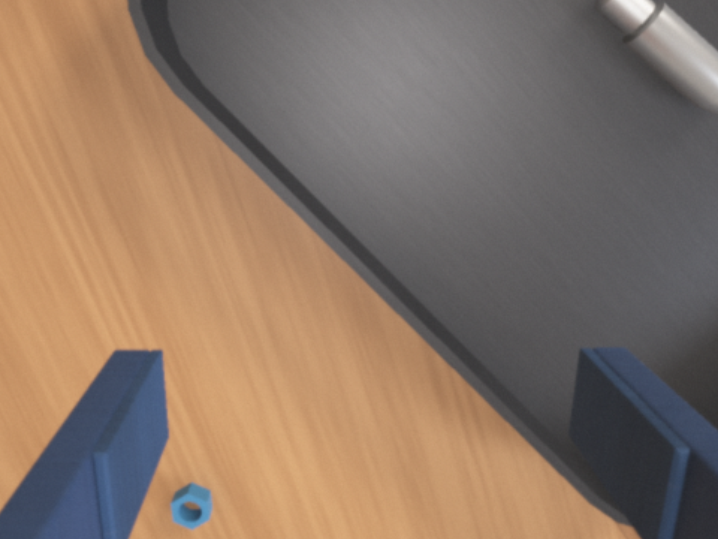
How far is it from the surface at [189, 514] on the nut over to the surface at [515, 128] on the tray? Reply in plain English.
It comes to 17.2 centimeters.
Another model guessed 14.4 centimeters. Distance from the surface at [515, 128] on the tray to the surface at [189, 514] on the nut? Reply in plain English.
Somewhere around 17.2 centimeters.
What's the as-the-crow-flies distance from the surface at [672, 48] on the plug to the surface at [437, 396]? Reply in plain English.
That's roughly 12.6 centimeters.
